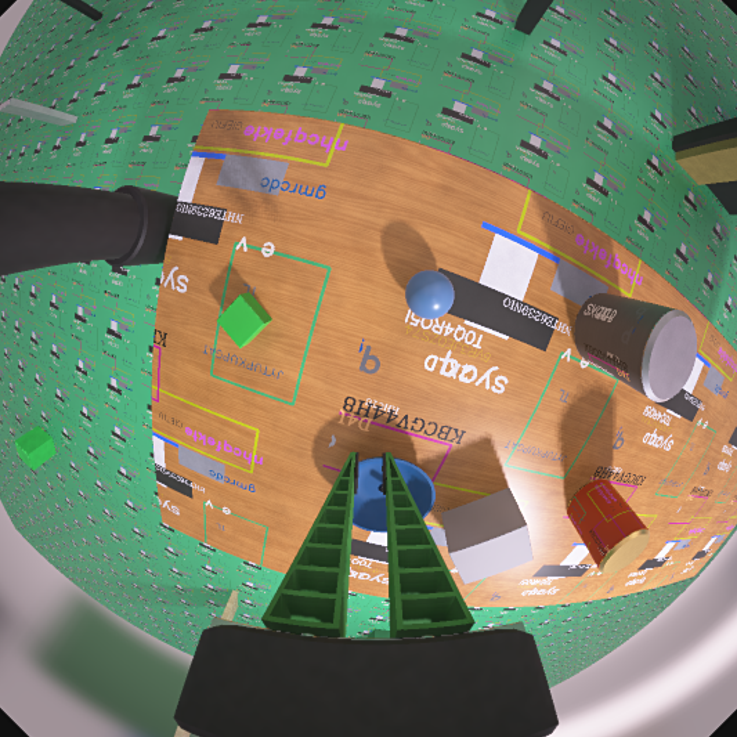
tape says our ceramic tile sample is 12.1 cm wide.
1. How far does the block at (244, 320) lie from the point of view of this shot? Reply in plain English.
The block at (244, 320) has a depth from the camera of 25.7 cm.
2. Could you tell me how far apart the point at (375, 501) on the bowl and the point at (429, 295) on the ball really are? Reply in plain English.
The straight-line distance between the point at (375, 501) on the bowl and the point at (429, 295) on the ball is 23.3 cm.
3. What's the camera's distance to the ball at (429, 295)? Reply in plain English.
In camera coordinates, the ball at (429, 295) has a depth of 22.6 cm.
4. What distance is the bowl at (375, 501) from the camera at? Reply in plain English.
In camera coordinates, the bowl at (375, 501) has a depth of 33.3 cm.
